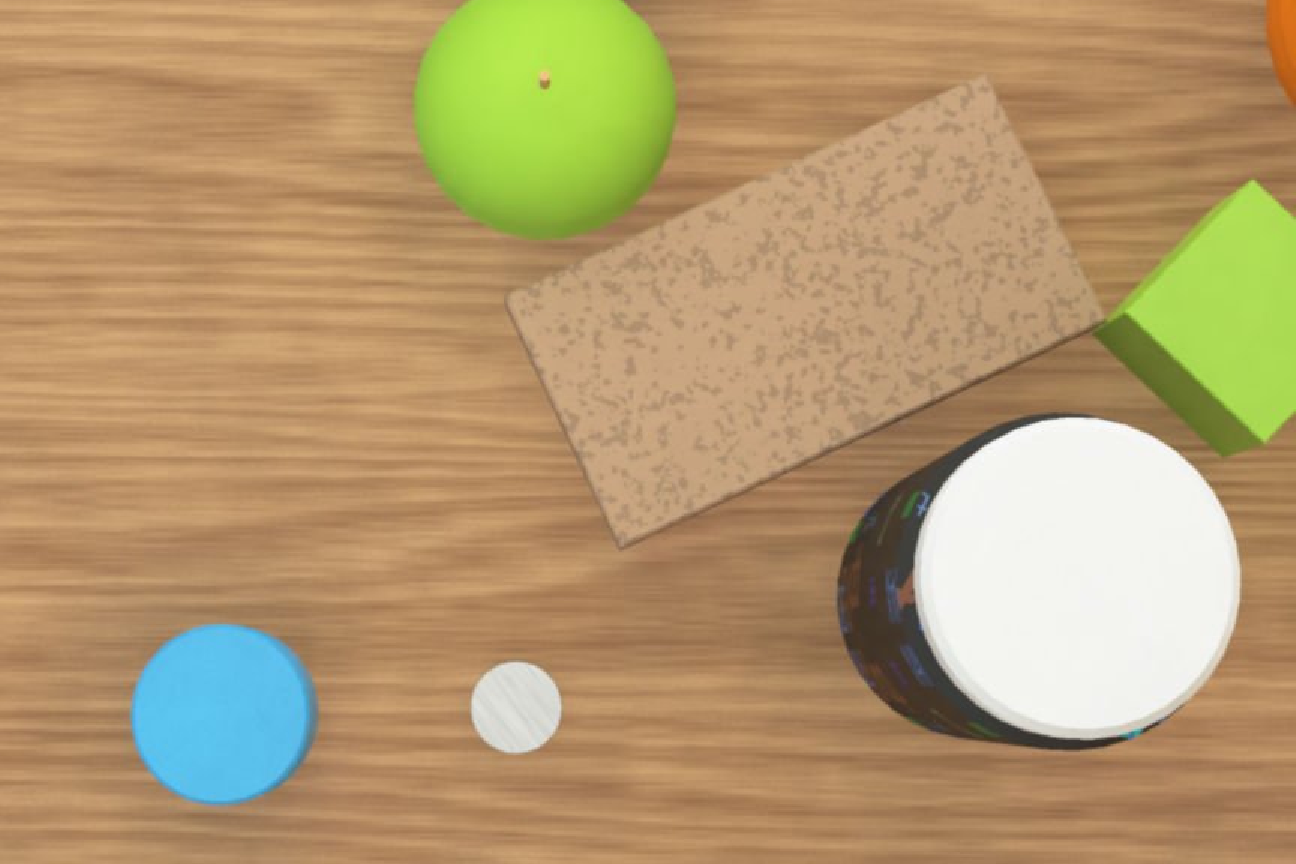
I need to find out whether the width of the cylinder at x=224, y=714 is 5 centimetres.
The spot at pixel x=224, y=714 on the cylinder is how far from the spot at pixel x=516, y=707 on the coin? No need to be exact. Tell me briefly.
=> About 7 centimetres apart.
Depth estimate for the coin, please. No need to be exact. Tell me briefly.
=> The depth is 73 centimetres.
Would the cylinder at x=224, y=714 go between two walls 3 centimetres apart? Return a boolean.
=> false
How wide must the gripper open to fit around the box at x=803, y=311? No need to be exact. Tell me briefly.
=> It measures about 7 centimetres.
